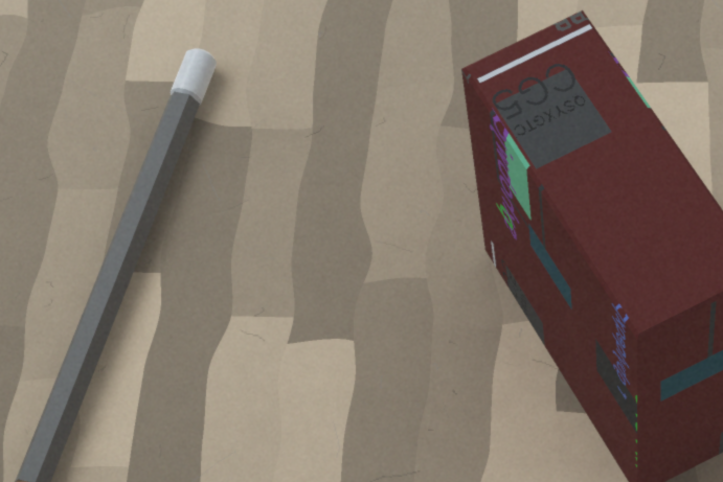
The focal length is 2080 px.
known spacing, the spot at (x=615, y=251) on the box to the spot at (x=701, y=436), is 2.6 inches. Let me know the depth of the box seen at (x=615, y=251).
approx. 15.7 inches
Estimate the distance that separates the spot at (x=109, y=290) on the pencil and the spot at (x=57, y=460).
approx. 1.7 inches
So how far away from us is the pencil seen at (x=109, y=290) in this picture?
approx. 19.3 inches
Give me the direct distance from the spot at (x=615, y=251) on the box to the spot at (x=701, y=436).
2.6 inches
